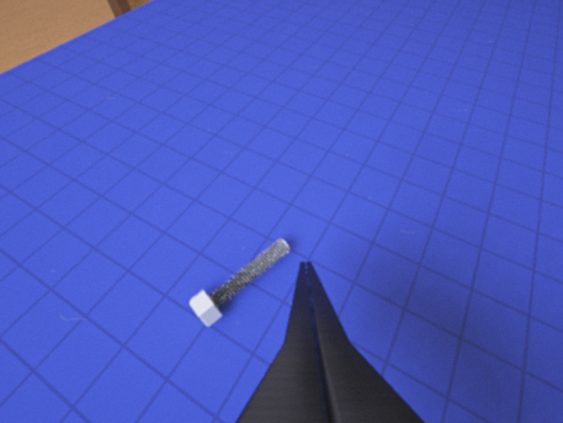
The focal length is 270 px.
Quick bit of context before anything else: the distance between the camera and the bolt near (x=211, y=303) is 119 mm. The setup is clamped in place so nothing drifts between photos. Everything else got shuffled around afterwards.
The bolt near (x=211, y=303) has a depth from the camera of 119 mm.
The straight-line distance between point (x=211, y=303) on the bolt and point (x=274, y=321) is 30 mm.
